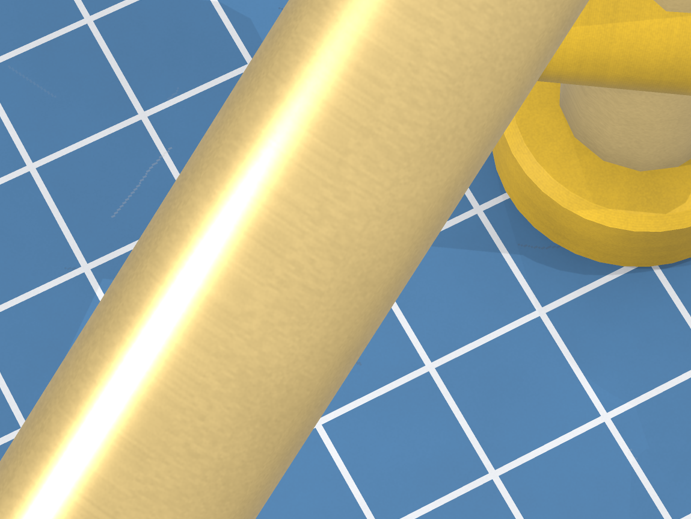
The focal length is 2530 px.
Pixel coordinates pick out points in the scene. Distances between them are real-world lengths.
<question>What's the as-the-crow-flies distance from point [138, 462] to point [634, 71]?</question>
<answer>10 in</answer>
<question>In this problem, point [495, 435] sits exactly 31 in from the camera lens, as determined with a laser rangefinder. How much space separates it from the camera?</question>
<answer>31 in</answer>
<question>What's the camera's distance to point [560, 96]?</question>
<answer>31.2 in</answer>
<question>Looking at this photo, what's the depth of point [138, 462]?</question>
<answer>20.3 in</answer>
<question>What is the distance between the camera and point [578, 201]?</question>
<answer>30.8 in</answer>
